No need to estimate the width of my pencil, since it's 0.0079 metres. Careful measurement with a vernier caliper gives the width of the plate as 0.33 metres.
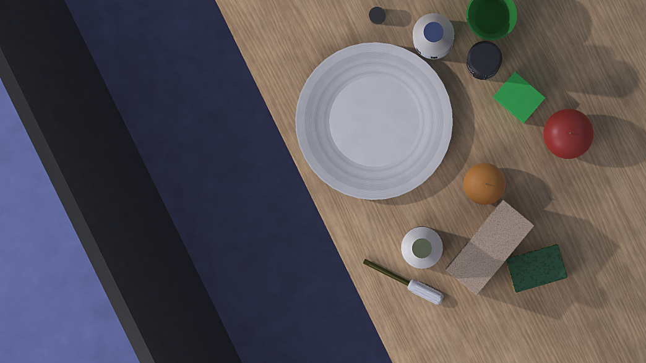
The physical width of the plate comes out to 0.33 metres.
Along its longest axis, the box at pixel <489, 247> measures 0.19 metres.
